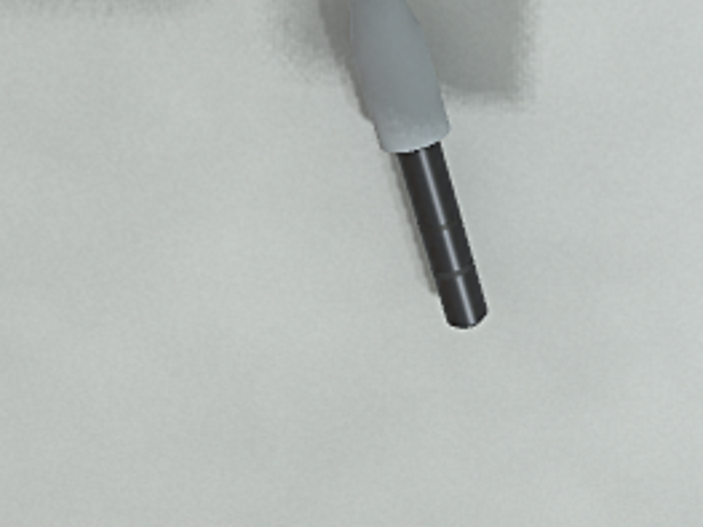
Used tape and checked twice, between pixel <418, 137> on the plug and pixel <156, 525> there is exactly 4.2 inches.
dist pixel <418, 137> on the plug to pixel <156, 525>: 4.2 inches.
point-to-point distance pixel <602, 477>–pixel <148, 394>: 3.6 inches.
